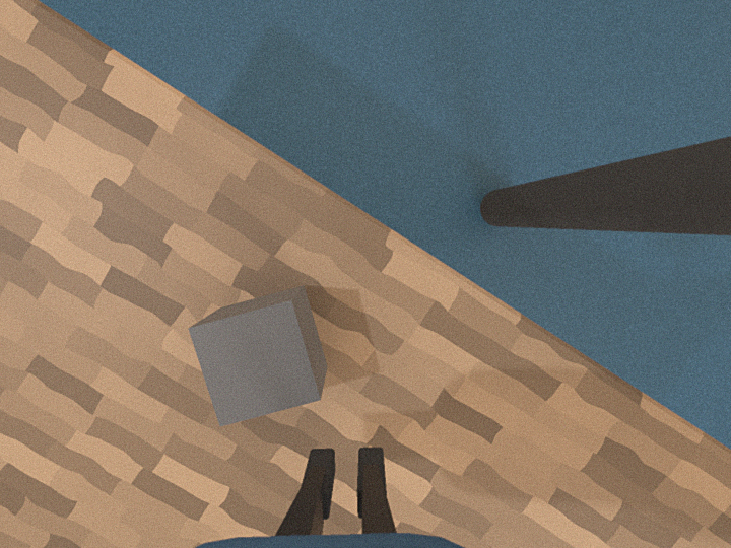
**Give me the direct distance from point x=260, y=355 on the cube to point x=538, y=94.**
~1104 mm

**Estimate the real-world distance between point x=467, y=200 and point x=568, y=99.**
~332 mm

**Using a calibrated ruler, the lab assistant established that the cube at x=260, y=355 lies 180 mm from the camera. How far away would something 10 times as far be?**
1800 mm

